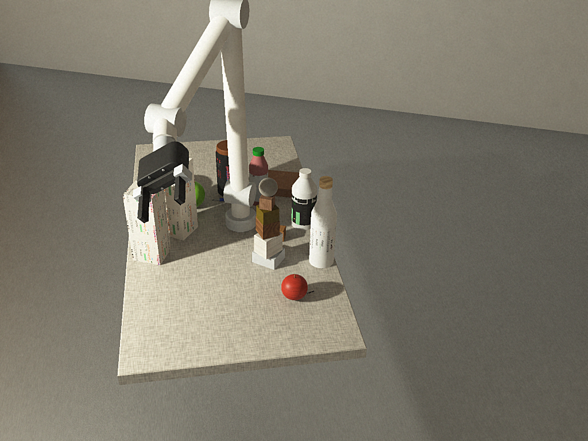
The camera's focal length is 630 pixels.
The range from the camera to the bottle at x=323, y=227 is 5 feet.
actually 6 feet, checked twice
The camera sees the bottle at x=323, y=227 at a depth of 6 feet.
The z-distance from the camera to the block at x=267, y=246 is 6 feet.
